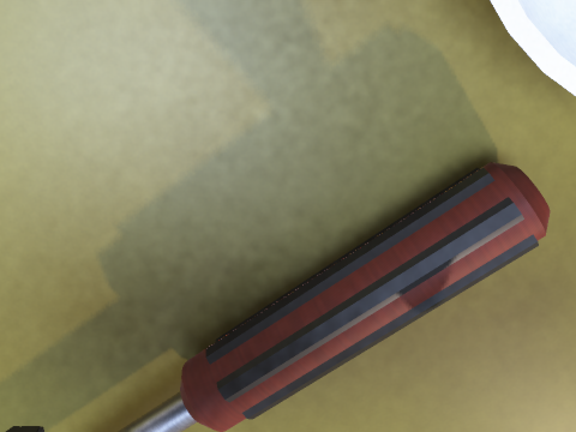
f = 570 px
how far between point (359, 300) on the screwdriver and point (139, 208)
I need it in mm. Approximately 46mm.
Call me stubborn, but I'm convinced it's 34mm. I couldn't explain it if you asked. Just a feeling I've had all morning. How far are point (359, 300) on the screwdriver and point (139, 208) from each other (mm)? About 46mm, straight-line.
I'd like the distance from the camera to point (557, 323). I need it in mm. Roughly 129mm from the viewpoint.
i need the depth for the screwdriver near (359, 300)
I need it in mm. The camera is 104mm from the screwdriver near (359, 300).
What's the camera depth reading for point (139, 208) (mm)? Approximately 112mm.
